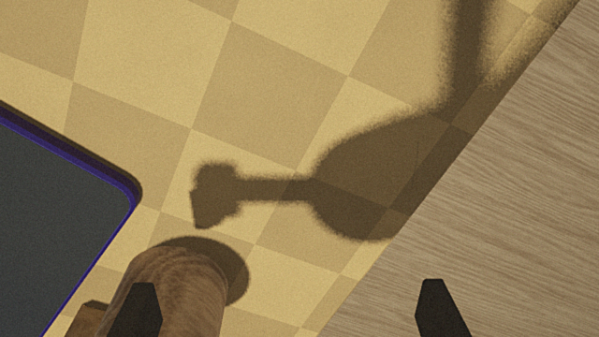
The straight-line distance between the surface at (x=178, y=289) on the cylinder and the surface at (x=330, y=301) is 8.1 cm.
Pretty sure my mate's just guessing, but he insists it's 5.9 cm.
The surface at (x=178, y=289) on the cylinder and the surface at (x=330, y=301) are 8.1 cm apart.
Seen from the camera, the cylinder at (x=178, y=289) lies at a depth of 17.7 cm.
